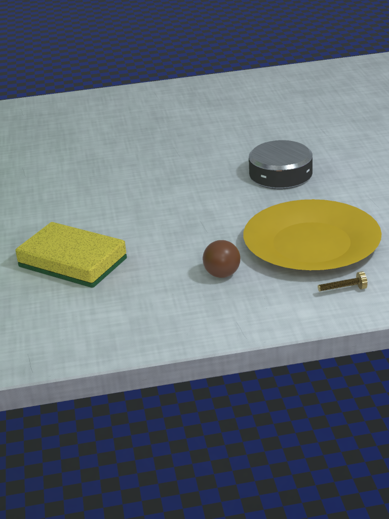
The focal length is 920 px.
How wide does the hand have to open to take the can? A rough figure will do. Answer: roughly 8 cm
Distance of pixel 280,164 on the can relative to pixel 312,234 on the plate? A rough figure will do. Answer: The distance is about 13 cm.
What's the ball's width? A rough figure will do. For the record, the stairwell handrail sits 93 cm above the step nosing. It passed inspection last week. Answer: 4 cm, roughly.
